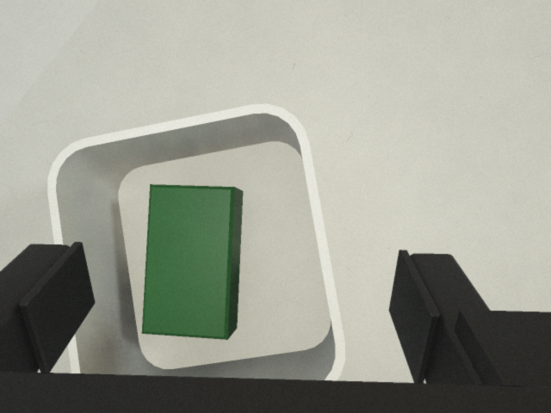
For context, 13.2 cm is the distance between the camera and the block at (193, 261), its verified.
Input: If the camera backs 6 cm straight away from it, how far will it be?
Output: 19.2 cm
